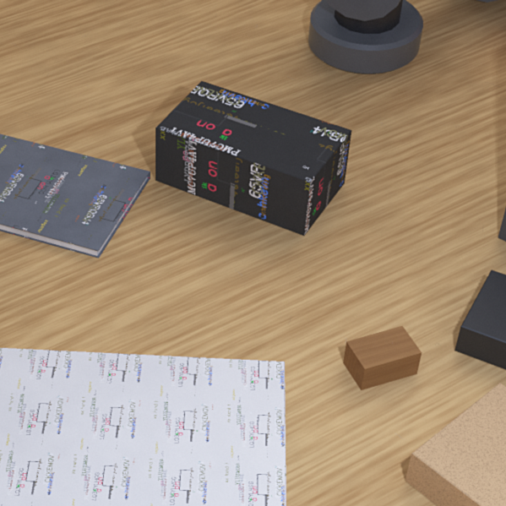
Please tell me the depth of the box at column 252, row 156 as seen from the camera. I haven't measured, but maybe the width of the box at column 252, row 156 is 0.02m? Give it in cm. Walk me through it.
Actual span ≈ 10.3 cm
Opposite edges: (232, 209), (267, 102)
Span in pixels = sqrt((267 - 232)^2 + (209 - 102)^2) = 113 px
Focal length ≈ 1190 px
Depth = focal length * actual span / span in pixels = 1190 * 10.3 / 113 = 108.5 cm
